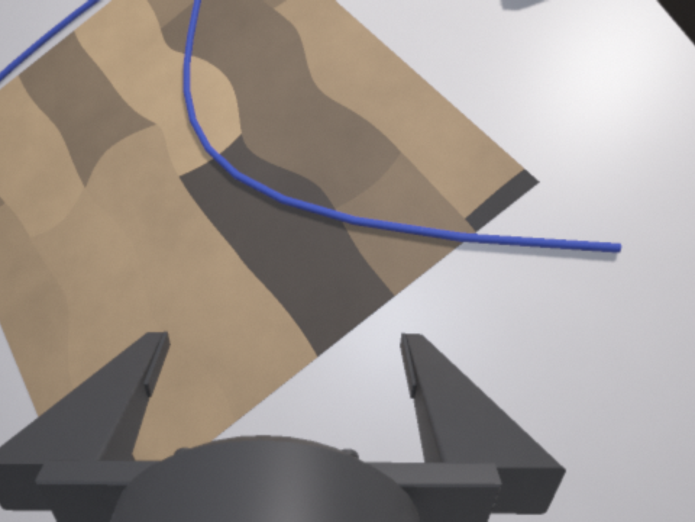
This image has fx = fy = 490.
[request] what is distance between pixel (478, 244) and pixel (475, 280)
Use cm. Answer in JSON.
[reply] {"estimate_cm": 1.9}
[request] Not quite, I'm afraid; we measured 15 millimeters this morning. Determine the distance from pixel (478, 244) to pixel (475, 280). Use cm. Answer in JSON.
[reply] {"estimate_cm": 1.5}
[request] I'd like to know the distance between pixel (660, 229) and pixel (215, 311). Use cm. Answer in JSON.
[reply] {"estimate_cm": 17.7}
